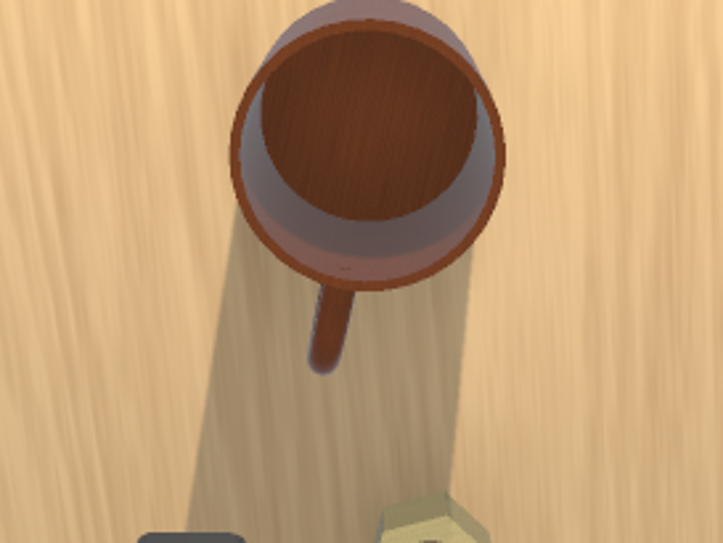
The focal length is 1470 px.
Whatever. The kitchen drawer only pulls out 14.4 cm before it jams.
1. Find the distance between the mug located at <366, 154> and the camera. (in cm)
Approximately 48 cm.
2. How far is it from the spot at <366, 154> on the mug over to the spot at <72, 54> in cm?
Approximately 10 cm.
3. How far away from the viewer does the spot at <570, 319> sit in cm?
Approximately 49.8 cm.
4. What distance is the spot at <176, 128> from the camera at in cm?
Approximately 48.2 cm.
